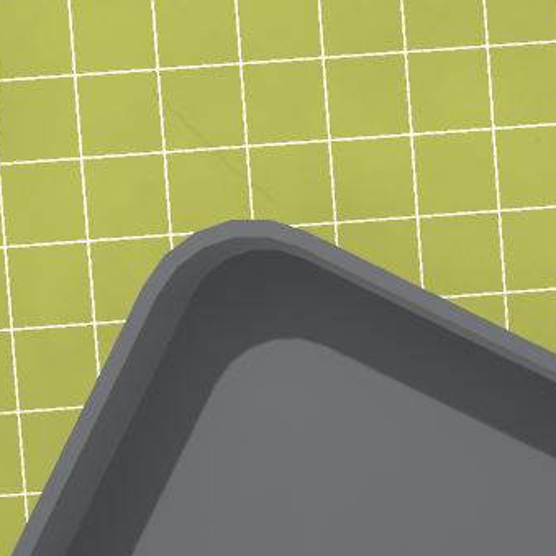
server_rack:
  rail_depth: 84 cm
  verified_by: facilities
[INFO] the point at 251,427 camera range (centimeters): 17.6
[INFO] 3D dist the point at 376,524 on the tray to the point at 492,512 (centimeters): 3.5
